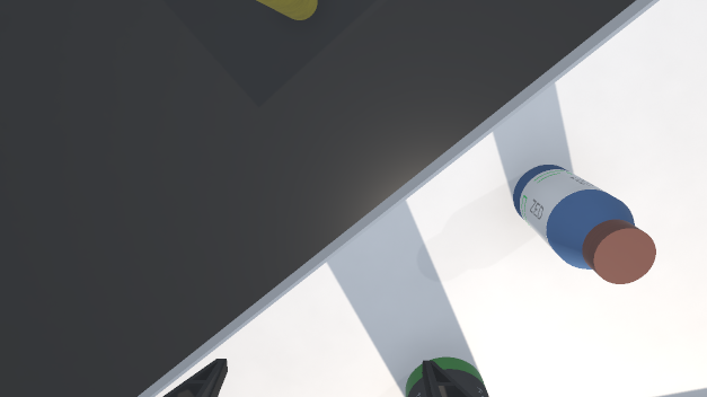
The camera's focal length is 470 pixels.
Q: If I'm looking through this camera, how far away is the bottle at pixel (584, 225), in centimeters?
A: Around 24.6 cm
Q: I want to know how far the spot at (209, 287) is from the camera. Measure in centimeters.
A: Around 135.5 cm
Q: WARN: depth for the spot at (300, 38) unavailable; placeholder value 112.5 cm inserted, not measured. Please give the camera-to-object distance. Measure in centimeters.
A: Around 115.1 cm
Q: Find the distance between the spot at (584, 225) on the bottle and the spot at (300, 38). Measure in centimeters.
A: Around 102.3 cm
